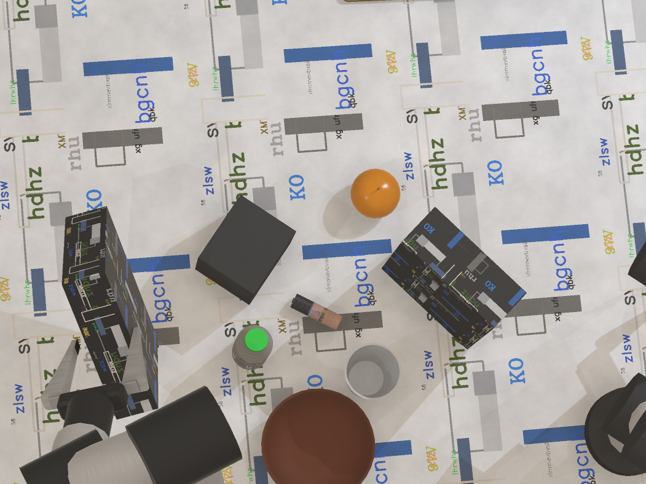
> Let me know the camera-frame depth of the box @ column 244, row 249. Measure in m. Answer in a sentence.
The distance from the camera to the box @ column 244, row 249 is 3.06 m.
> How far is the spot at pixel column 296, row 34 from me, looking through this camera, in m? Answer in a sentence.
The spot at pixel column 296, row 34 sits 3.22 m from the camera.
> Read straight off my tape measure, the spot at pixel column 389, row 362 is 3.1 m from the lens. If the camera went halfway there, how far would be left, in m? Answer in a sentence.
It works out to 1.55 m.
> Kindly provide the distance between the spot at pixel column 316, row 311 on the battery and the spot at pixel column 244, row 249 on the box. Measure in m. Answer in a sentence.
From the spot at pixel column 316, row 311 on the battery to the spot at pixel column 244, row 249 on the box it is 0.15 m.
